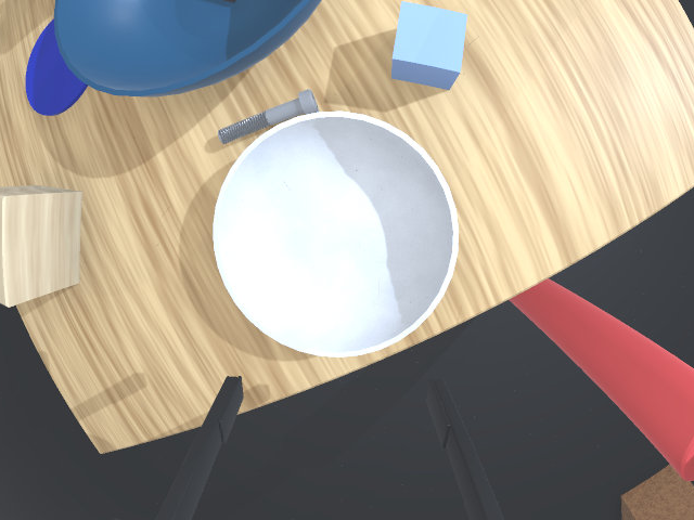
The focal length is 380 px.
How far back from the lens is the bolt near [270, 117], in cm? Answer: 20.2 cm
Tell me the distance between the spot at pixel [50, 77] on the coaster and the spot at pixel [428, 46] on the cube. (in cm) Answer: 29.4 cm
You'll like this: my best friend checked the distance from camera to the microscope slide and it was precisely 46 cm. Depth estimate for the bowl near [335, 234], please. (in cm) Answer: 21.9 cm
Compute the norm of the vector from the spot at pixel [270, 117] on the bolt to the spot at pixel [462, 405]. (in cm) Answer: 112.6 cm
